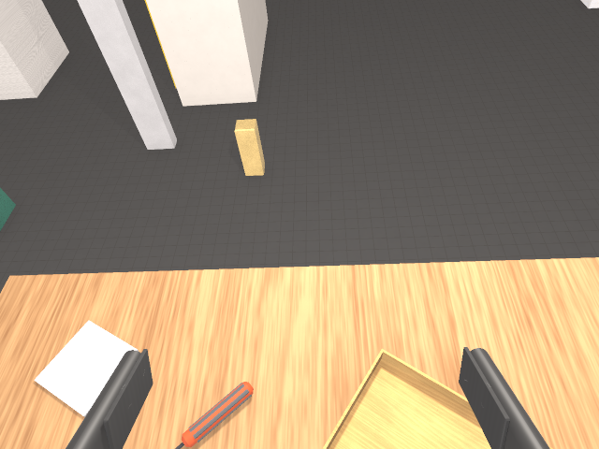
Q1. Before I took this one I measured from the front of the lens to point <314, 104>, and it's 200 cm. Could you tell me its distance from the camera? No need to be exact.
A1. 200 cm.

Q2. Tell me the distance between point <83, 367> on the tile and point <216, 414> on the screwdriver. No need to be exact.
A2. 16 cm.

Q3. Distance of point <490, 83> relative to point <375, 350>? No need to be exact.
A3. 195 cm.

